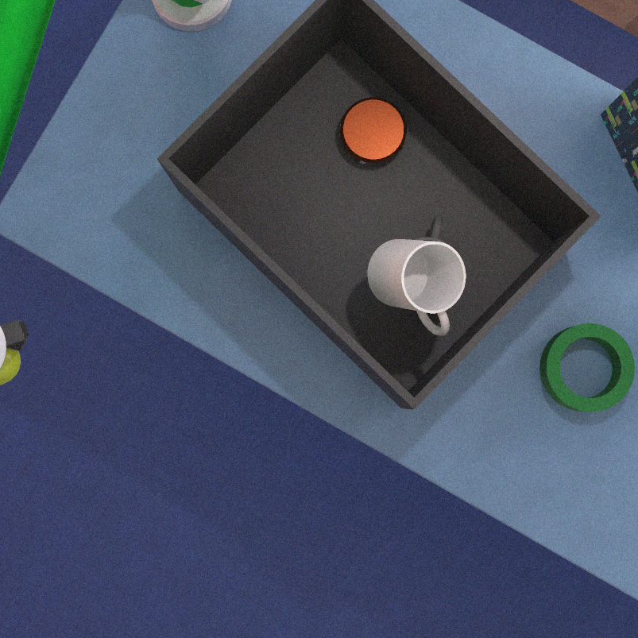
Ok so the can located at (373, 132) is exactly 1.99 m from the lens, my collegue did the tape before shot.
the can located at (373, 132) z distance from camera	1.99 m
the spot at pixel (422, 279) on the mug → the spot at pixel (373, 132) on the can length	0.27 m
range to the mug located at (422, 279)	1.88 m
